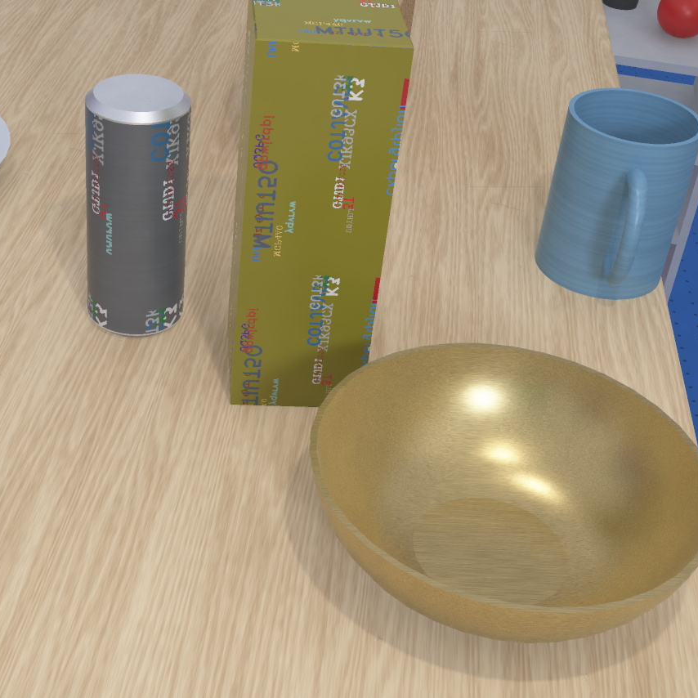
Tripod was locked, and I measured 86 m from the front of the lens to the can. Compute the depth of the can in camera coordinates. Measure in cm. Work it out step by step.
86 m can't be right, so I'll go by the picture.
Actual size ≈ 13.9 cm
Edge pixels: (138, 74), (138, 337)
Size in the image = 337 − 74 = 263 px
Focal length ≈ 1270 px
Depth = focal length × actual size ÷ size in the image = 1270 × 13.9 ÷ 263 = 67.1 cm
